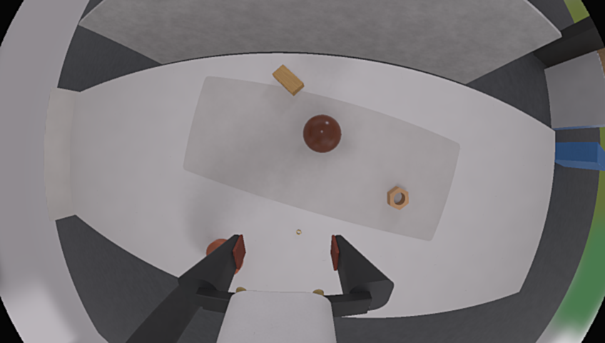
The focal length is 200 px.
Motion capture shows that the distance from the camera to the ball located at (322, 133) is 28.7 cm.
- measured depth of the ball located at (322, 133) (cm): 28.7
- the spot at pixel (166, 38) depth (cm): 68.6
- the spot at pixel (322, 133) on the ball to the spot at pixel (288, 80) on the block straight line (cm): 12.2
